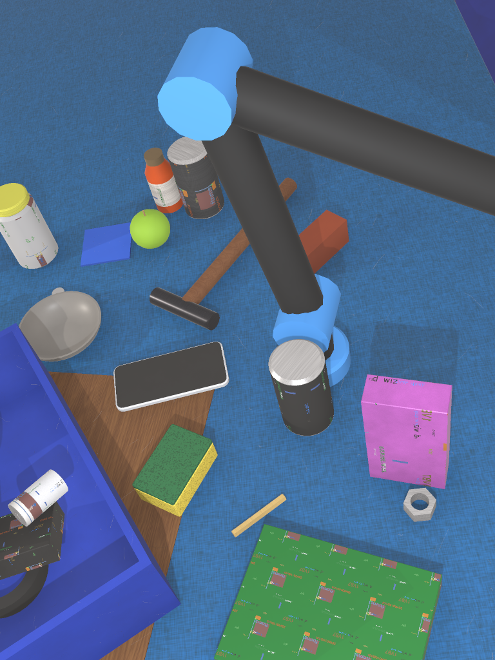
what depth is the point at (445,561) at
It's roughly 850 mm from the lens.

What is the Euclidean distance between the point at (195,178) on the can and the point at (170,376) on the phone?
Estimated: 322 mm.

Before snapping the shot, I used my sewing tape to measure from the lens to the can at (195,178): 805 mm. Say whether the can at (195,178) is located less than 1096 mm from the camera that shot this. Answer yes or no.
Yes

